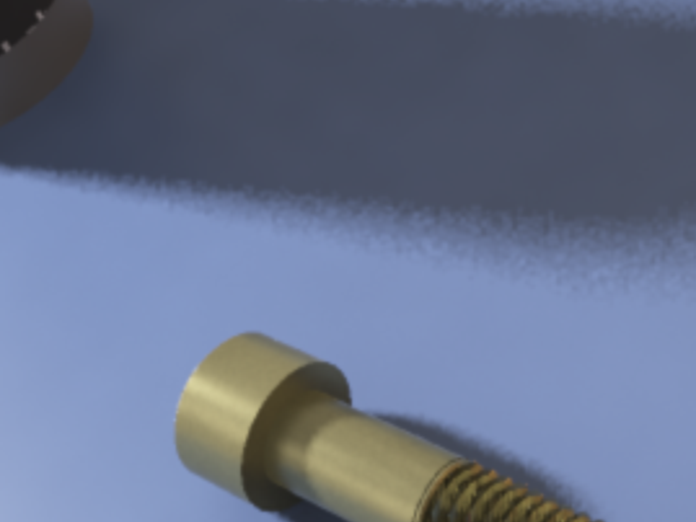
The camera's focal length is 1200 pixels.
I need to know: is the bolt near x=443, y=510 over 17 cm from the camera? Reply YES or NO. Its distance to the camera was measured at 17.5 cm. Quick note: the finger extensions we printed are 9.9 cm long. YES
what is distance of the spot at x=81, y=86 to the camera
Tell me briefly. The spot at x=81, y=86 sits 31.1 cm from the camera.
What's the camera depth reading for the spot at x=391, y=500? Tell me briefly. The z-distance from the camera to the spot at x=391, y=500 is 17.8 cm.
